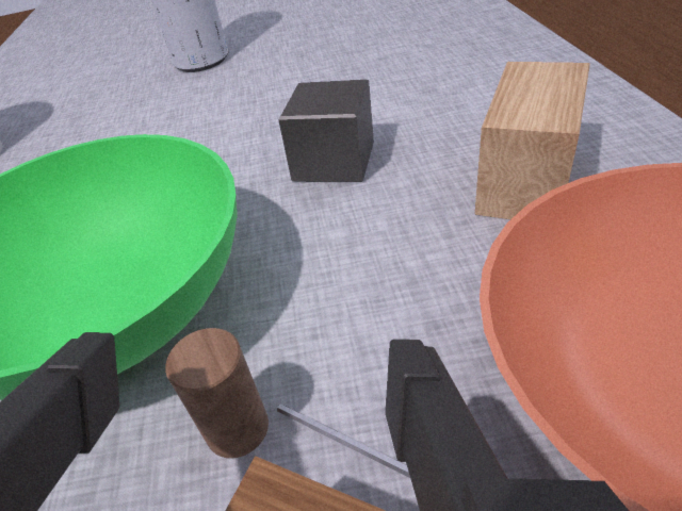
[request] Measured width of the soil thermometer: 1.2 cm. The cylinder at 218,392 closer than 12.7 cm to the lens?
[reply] no
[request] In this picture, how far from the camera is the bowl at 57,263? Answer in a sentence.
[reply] The camera sees the bowl at 57,263 at a depth of 26.3 cm.
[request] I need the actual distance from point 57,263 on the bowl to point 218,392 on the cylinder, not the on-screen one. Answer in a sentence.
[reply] Point 57,263 on the bowl and point 218,392 on the cylinder are 16.2 cm apart.
